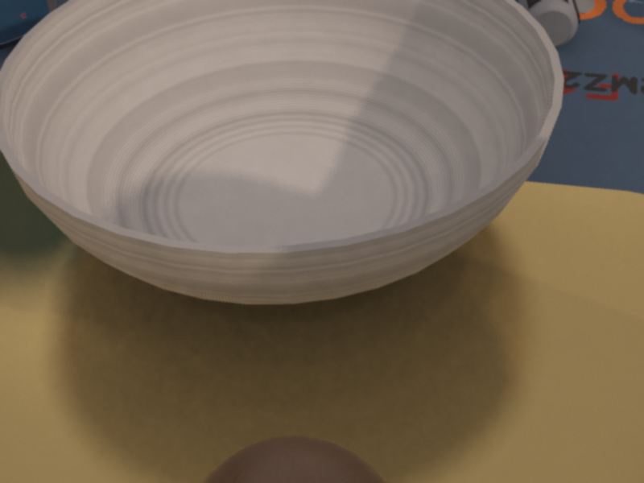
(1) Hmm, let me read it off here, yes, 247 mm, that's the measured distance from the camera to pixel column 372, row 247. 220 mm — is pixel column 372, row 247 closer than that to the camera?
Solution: no
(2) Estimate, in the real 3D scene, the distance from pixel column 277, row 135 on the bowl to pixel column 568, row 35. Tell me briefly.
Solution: Straight-line distance, pixel column 277, row 135 on the bowl to pixel column 568, row 35: 103 mm.
